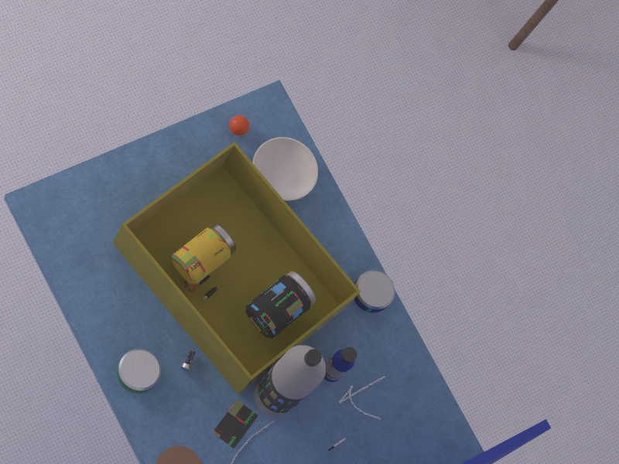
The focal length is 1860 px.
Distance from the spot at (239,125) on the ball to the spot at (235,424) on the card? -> Around 0.63m
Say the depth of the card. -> Around 3.73m
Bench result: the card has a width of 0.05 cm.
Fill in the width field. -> That 0.05 cm doesn't fit this picture. I'd estimate 0.05m.
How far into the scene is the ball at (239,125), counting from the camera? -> Around 3.9m
